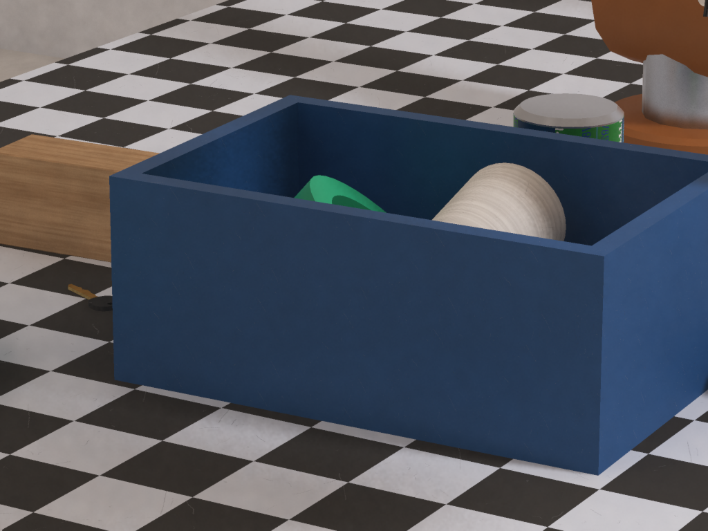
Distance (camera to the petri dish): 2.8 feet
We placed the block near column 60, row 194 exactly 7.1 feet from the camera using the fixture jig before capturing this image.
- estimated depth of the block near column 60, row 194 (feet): 7.1
